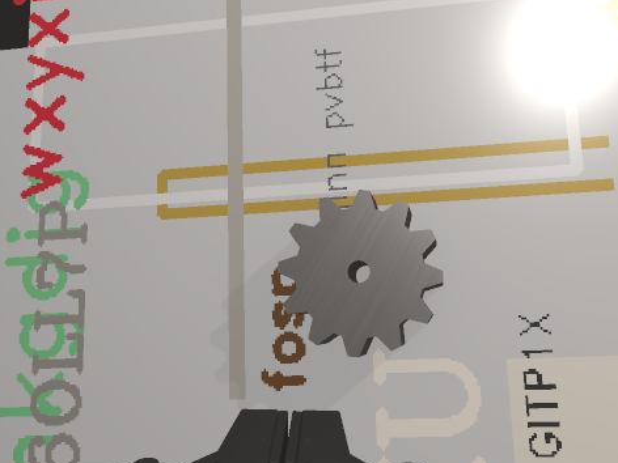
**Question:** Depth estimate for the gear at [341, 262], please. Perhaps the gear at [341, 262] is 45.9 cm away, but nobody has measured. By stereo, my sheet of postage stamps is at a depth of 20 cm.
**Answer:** 19 cm.

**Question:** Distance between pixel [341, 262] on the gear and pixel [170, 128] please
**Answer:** 8.1 cm.

